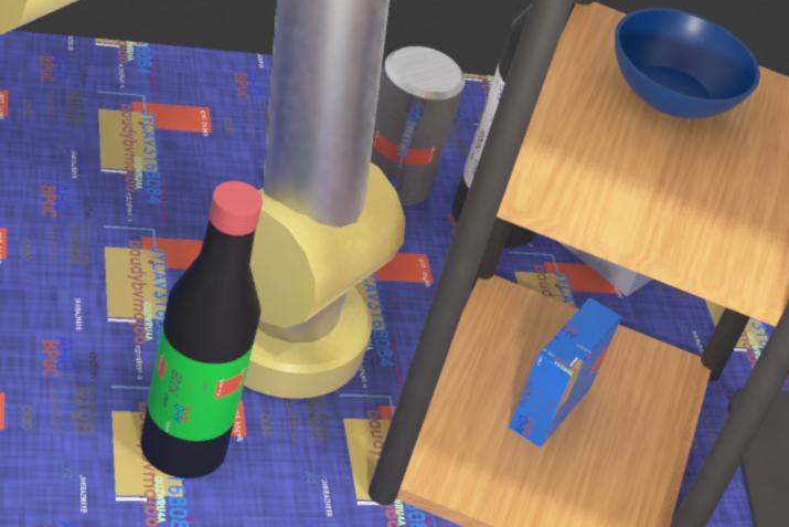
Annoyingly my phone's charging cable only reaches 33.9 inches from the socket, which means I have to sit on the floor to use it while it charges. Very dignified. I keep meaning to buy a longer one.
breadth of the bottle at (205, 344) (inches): 2.3
